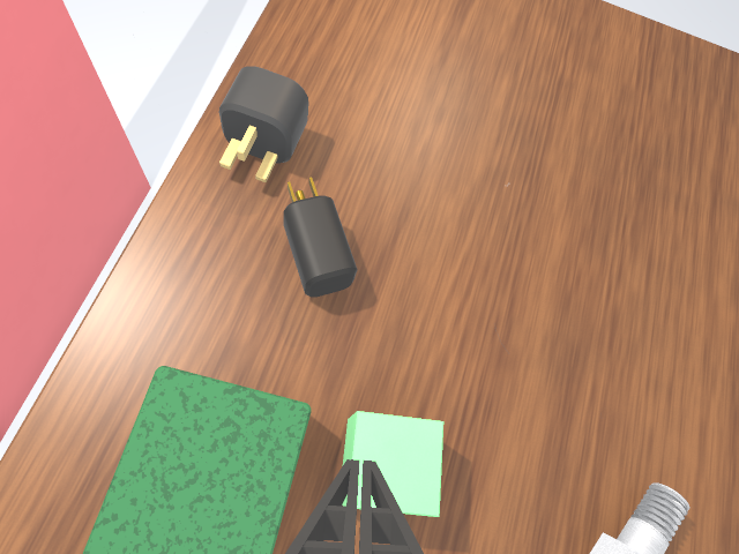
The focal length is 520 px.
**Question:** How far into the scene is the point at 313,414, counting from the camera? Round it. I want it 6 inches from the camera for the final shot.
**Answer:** 11 inches

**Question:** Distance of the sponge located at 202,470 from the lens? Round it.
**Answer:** 9 inches

